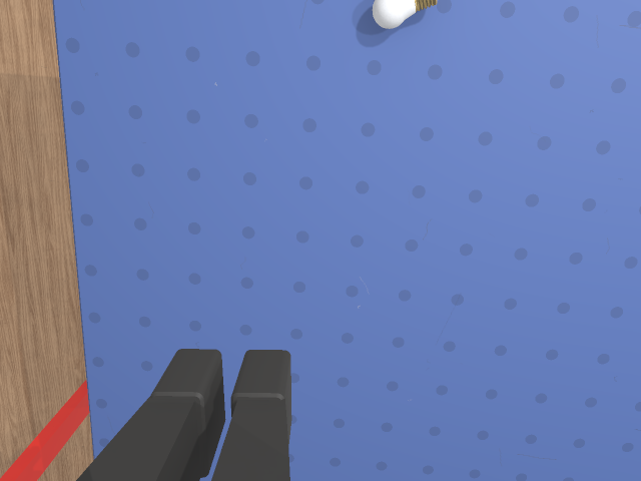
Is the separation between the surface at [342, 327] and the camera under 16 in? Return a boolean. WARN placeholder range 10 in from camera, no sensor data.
true
